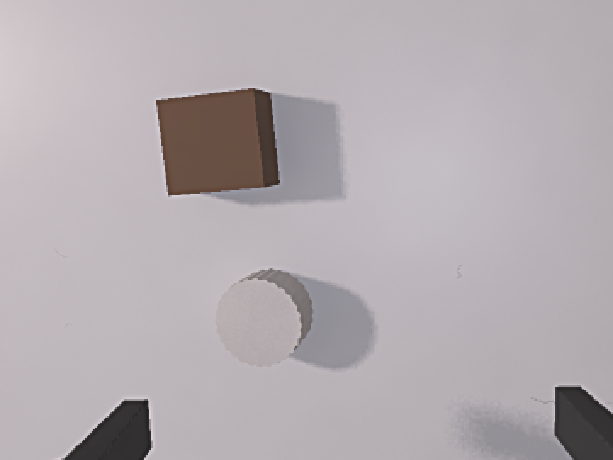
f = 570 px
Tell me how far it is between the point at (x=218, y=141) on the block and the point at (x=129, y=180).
0.048 meters.

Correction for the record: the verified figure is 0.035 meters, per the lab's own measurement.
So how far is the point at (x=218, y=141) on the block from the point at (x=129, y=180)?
0.035 meters.

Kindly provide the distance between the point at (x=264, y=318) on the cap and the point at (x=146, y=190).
0.048 meters.

